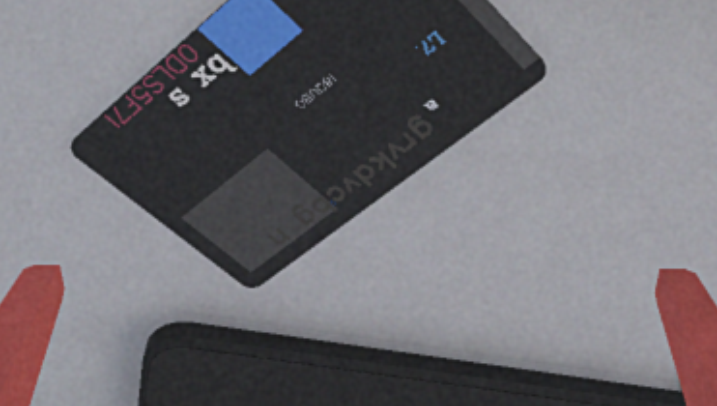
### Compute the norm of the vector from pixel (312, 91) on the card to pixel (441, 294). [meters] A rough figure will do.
roughly 0.06 metres

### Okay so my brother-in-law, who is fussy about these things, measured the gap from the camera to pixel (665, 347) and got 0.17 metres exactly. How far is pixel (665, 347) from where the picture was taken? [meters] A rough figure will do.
0.17 metres

